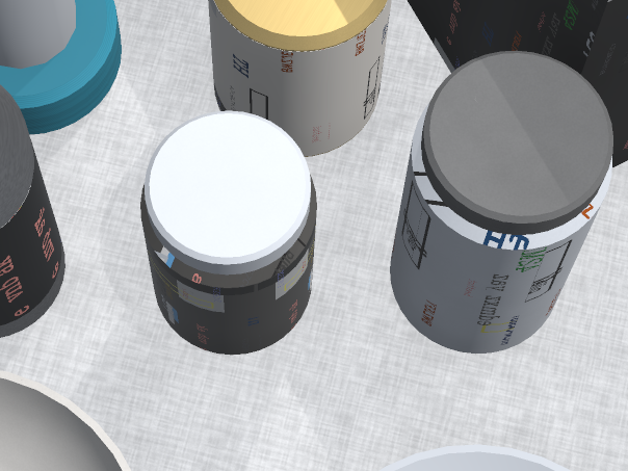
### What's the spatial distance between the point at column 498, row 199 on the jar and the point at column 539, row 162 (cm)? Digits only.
2

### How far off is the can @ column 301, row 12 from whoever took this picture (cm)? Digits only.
68.1

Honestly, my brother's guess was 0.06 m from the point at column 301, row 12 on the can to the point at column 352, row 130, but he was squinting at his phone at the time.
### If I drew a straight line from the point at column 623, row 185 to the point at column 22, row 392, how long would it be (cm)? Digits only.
27.8

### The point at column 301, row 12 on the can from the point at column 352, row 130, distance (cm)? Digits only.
10

